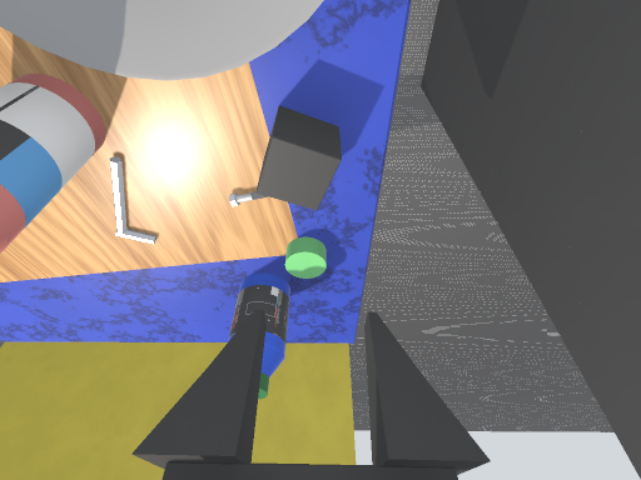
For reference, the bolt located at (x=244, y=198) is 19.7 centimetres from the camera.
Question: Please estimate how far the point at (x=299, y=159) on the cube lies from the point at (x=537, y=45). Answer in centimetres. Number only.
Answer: 42.5

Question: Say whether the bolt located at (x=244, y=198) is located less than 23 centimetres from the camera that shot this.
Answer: yes

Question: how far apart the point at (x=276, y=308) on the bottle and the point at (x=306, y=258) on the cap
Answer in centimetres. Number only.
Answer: 4.8

